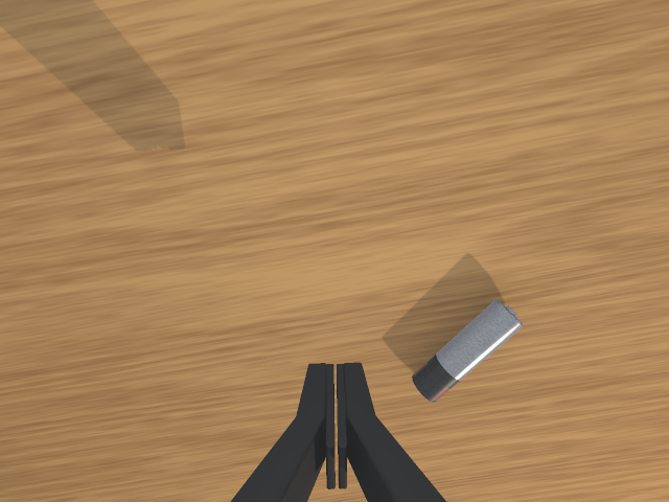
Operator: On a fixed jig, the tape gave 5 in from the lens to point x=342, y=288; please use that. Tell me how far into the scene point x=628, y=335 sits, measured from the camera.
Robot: 5.4 in
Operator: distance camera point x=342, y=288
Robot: 5 in
